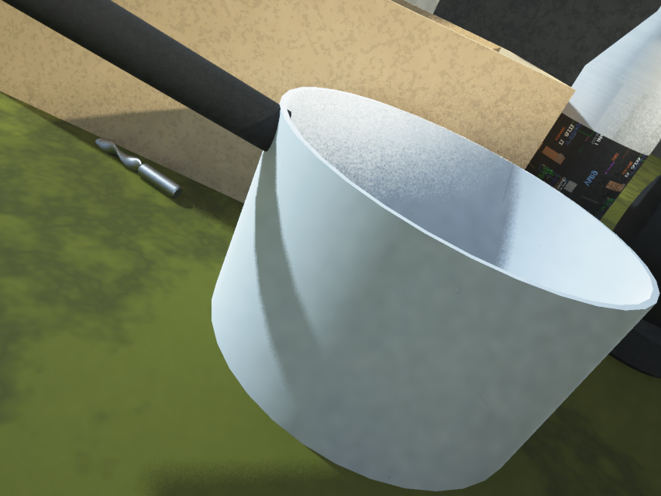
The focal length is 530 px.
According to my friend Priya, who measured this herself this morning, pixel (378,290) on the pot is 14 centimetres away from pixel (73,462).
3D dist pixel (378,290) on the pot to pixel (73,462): 14 centimetres.
